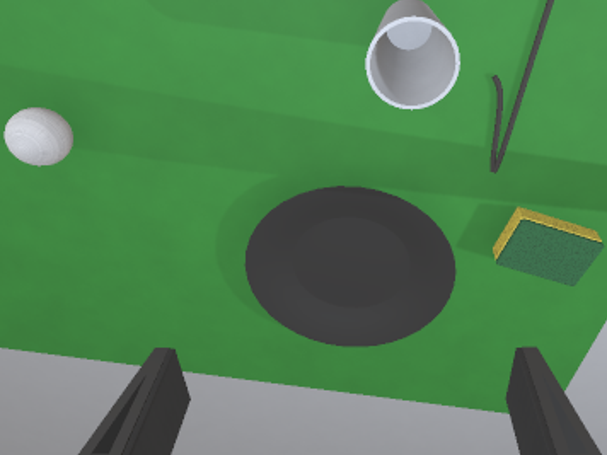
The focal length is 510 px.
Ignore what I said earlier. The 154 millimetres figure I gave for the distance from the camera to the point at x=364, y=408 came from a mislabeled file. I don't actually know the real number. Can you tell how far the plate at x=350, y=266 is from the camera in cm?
60.5 cm
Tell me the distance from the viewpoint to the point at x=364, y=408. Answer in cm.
178.8 cm
